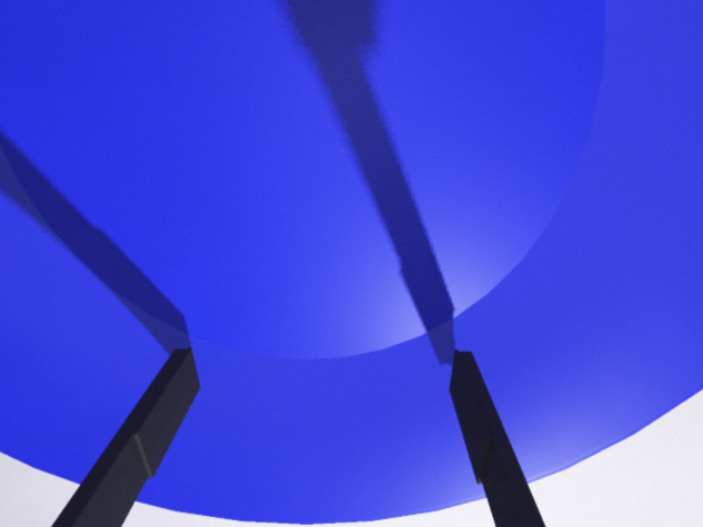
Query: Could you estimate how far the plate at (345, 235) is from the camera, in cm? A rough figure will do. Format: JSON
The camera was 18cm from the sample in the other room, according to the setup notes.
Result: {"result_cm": 10}
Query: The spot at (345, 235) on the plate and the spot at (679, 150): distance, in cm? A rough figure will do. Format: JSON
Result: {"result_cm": 8}
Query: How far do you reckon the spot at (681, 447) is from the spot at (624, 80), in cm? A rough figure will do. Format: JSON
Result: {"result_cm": 14}
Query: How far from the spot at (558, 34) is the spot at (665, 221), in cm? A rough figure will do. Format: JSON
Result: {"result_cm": 5}
